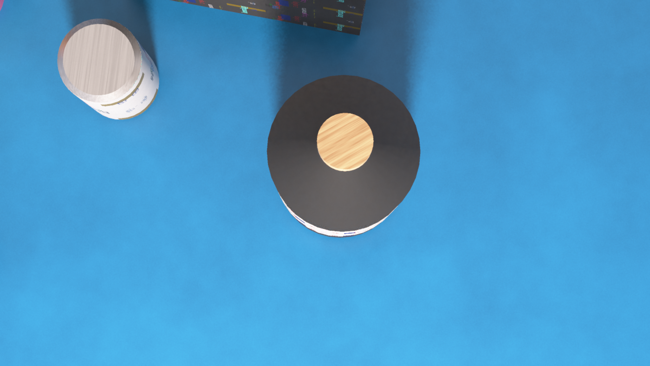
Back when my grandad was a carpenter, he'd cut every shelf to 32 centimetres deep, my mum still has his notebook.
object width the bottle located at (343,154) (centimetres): 8.9
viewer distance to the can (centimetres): 117.5
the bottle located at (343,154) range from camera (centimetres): 99.5
